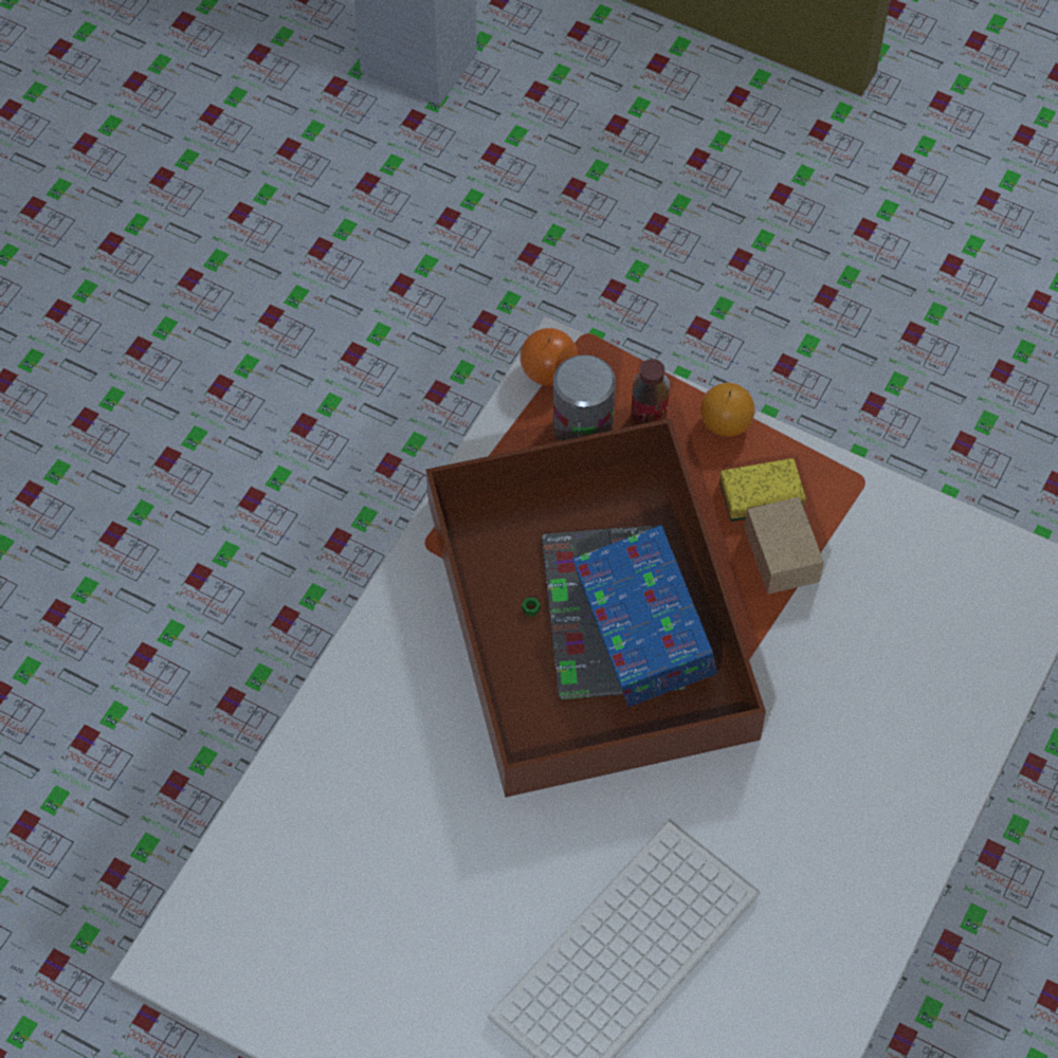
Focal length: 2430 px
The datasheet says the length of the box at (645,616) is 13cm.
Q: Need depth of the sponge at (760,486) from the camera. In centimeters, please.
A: 208
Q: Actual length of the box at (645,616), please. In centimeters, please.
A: 13
